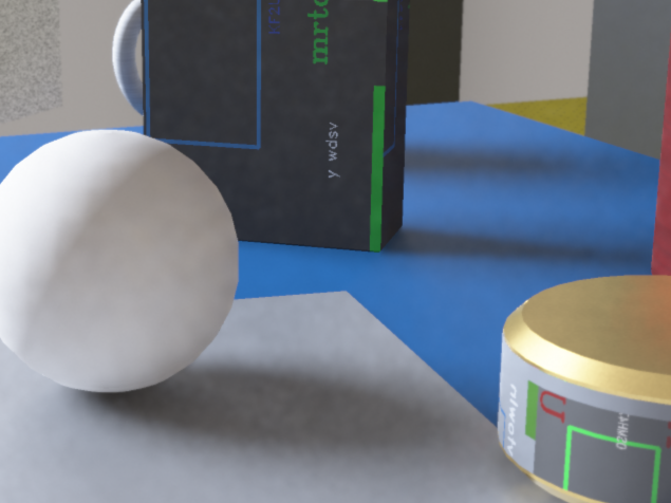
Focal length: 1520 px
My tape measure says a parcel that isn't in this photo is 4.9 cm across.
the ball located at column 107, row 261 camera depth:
36.4 cm
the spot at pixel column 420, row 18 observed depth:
213.6 cm
